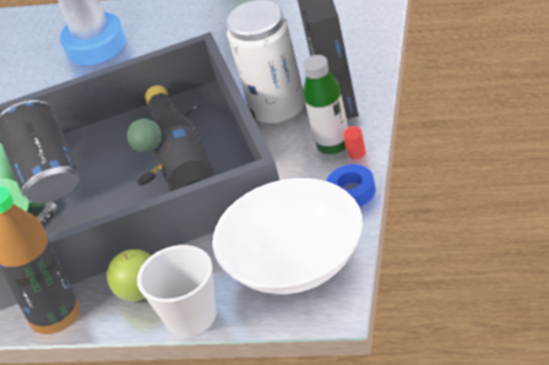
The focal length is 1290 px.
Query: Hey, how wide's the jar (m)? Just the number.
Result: 0.07
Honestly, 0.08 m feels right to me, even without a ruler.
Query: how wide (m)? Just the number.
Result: 0.07
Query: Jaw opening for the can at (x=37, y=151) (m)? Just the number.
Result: 0.07
